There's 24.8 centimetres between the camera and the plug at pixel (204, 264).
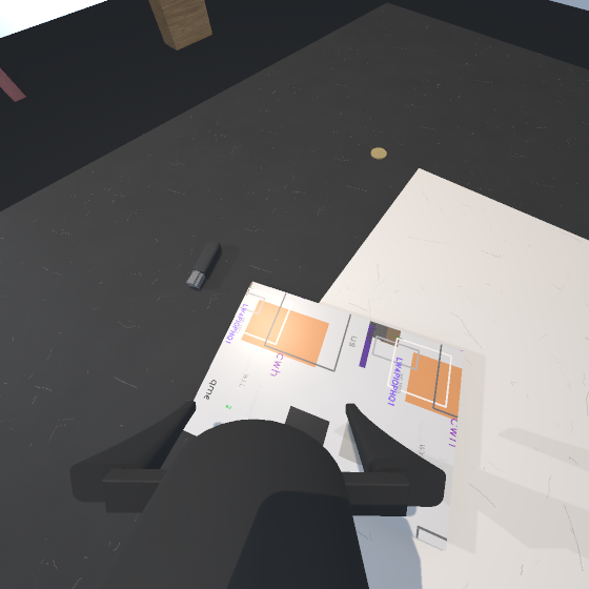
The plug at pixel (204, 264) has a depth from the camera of 24.8 centimetres.
